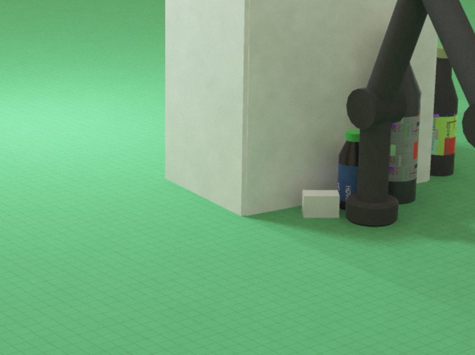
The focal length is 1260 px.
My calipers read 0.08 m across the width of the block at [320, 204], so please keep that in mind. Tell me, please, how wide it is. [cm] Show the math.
Real span = 8.0 cm (from the question)
There's nothing to calculate: the width is 8.0 cm.
